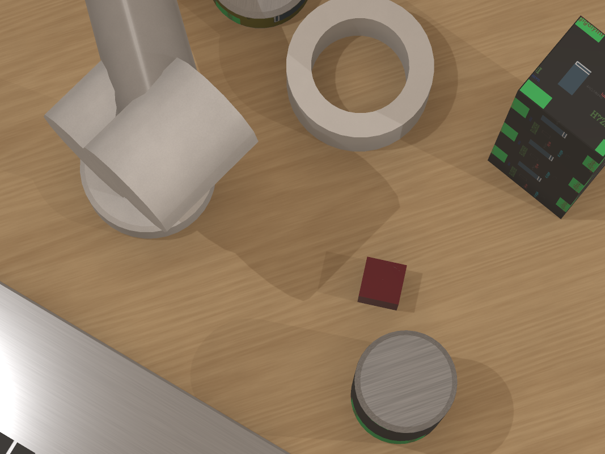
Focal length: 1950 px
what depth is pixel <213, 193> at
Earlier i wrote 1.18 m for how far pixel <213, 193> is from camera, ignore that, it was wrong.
about 1.53 m
